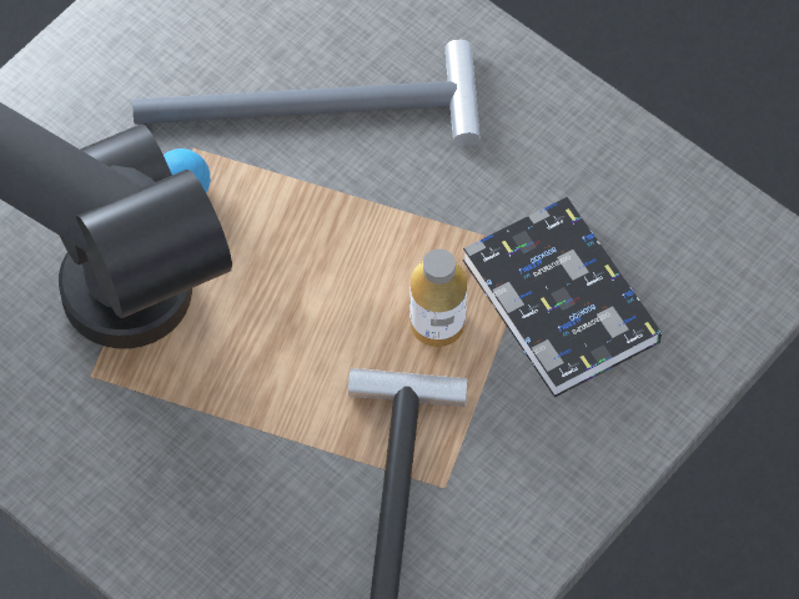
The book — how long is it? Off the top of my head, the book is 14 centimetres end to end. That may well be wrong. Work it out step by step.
Distance from the camera ≈ 263.9 cm
Endpoints: (513, 224), (610, 368)
Apparent size = sqrt((610 - 513)^2 + (368 - 224)^2) = 174 px
Focal length ≈ 2770 px
Real size = distance from the camera * apparent size / focal length = 263.9 * 174 / 2770 = 16.6 cm
